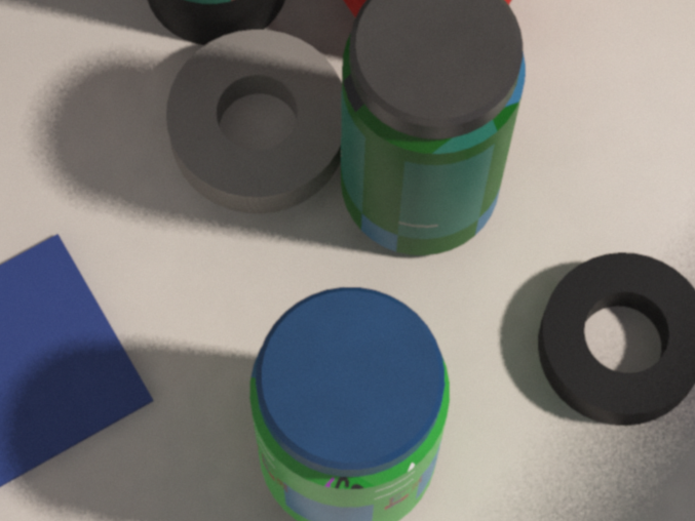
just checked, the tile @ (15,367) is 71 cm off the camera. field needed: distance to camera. 71 cm
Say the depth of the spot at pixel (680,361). 69.7 cm
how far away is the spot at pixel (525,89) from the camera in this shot 74.9 cm
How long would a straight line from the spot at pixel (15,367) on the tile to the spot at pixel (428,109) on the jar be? 19.7 cm
